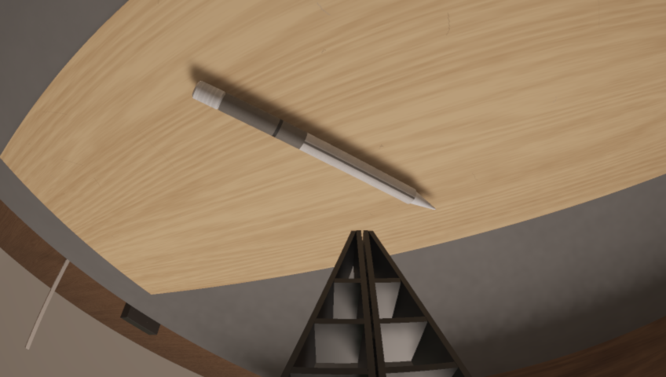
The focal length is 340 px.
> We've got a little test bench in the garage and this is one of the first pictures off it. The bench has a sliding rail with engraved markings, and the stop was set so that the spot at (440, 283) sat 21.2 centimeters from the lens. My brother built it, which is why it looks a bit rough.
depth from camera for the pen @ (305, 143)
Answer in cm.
about 13 centimeters
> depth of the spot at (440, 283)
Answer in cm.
21.2 centimeters
